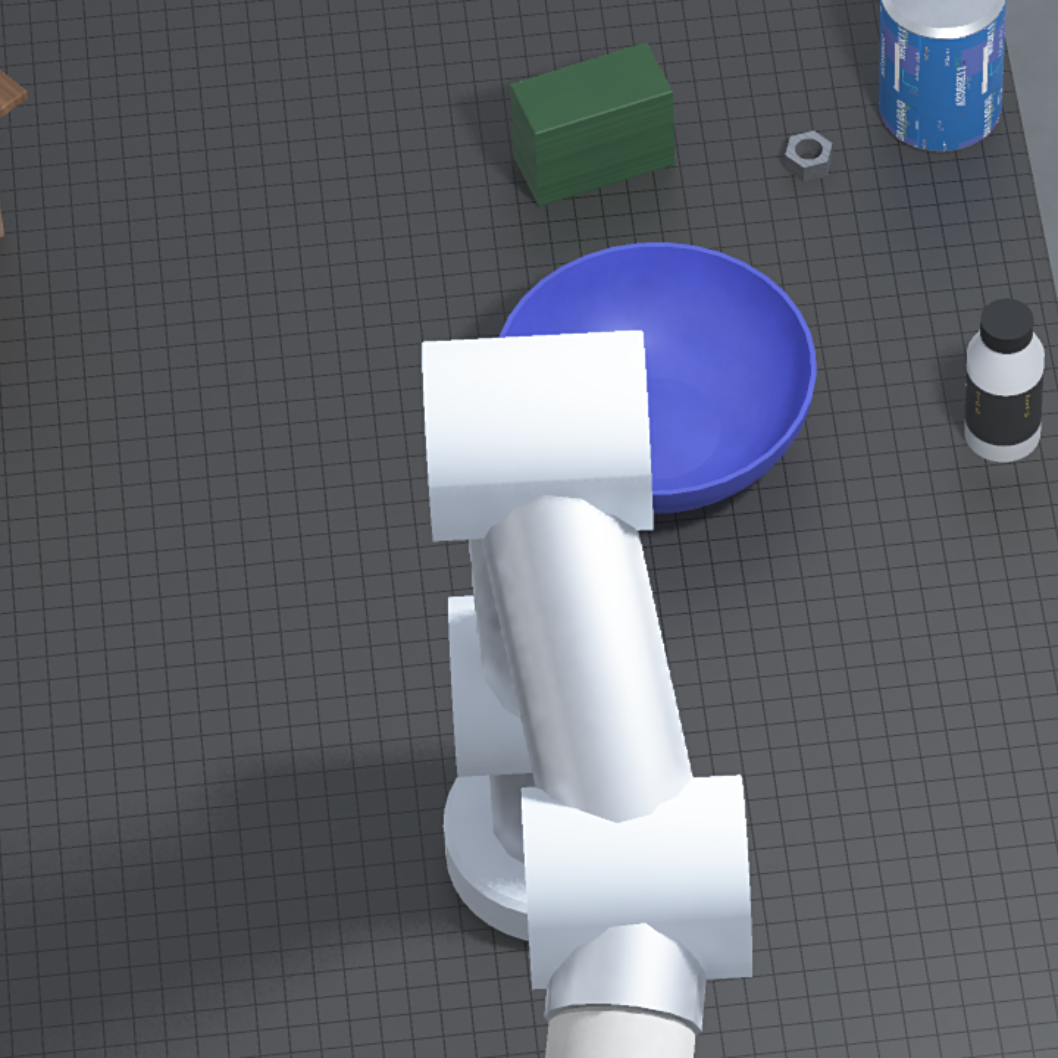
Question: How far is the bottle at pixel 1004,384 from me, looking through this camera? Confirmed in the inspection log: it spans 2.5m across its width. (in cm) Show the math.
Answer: 2.5m can't be right, so I'll go by the picture.
Physical span ≈ 4.3 cm
Opposite edges: (965, 378), (1042, 381)
Apparent span = √((1042 - 965)² + (381 - 378)²) = 77 px
Focal length ≈ 6220 px
Distance from the camera = focal length × physical span / apparent span = 6220 × 4.3 / 77 = 347.4 cm
